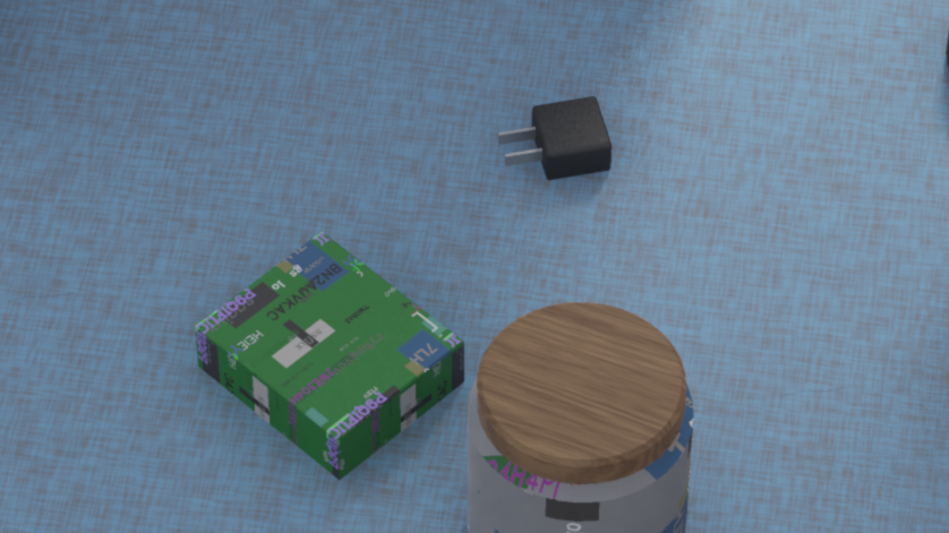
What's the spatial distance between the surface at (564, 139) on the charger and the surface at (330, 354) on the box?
0.16 meters.
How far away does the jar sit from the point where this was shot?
1.56 meters.
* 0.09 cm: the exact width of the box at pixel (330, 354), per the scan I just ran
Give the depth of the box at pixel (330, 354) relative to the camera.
1.68 meters.
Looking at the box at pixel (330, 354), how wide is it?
Roughly 0.09 meters. The 0.09 cm figure must have the wrong number or unit.
